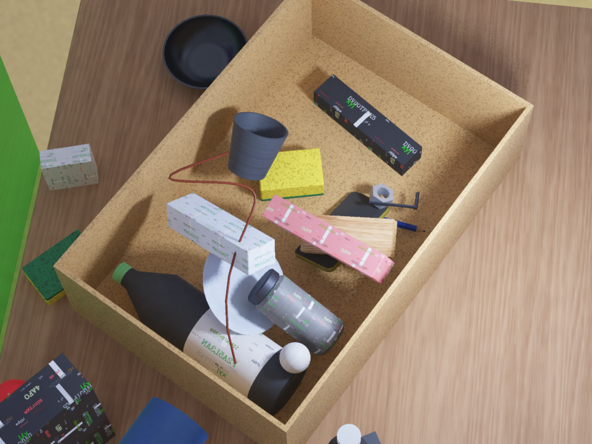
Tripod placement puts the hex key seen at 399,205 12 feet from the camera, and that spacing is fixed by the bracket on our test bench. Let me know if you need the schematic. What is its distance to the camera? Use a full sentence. Along the camera's viewing axis, the hex key seen at 399,205 is 12 feet out.
